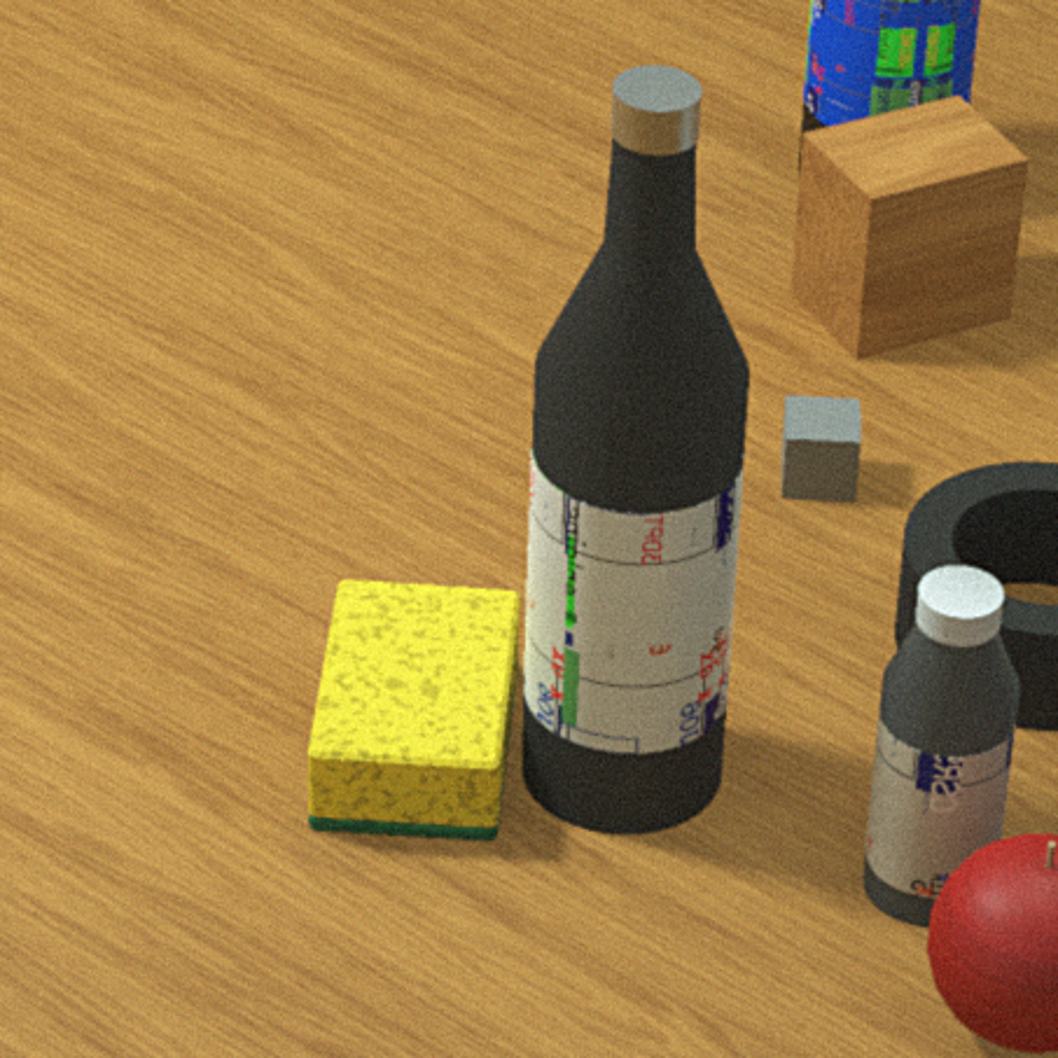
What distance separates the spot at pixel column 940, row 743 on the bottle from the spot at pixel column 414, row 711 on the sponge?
approximately 0.21 metres
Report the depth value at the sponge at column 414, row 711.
approximately 1.59 metres
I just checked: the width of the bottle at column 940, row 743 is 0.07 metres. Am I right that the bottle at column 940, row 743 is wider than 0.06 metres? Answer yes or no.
yes
